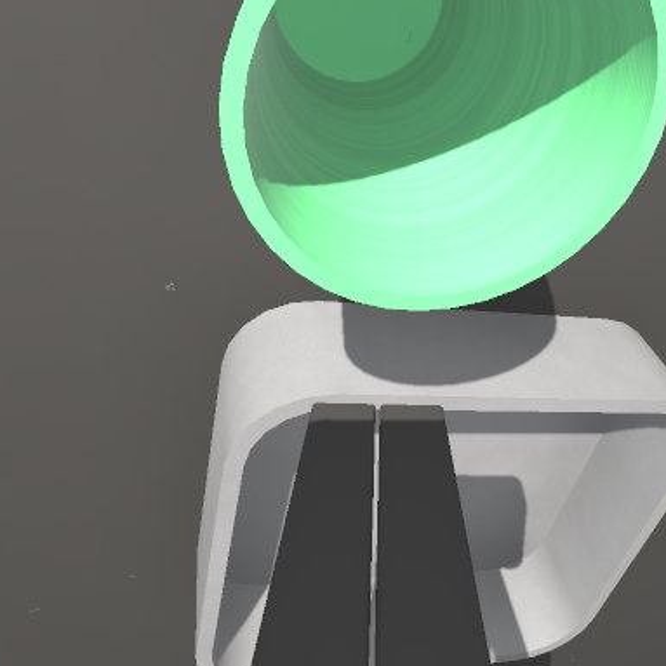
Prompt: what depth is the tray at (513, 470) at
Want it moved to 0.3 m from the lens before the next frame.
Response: Along the camera's viewing axis, the tray at (513, 470) is 0.276 m out.

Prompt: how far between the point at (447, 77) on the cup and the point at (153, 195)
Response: The vector from the point at (447, 77) on the cup to the point at (153, 195) has a length of 0.083 m.

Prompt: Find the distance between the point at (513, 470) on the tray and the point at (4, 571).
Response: The direct distance between the point at (513, 470) on the tray and the point at (4, 571) works out to 0.197 m.

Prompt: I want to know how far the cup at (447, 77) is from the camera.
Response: The cup at (447, 77) is at a depth of 0.149 m.

